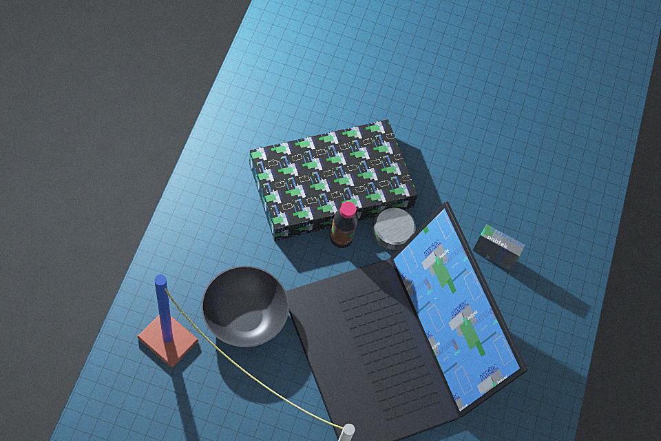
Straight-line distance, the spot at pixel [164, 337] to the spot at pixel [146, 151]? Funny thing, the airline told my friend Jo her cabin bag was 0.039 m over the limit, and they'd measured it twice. approx. 1.24 m
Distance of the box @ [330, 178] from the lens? approx. 2.07 m
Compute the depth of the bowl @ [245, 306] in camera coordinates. approx. 1.99 m
